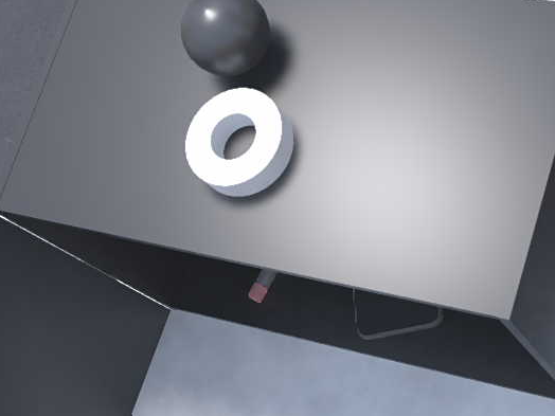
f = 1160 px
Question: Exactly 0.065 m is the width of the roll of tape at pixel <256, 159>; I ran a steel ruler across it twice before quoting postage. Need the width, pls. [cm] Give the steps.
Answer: Physical span ≈ 6.5 cm (from the question)
No estimate is needed, so the answer is 6.5 cm.
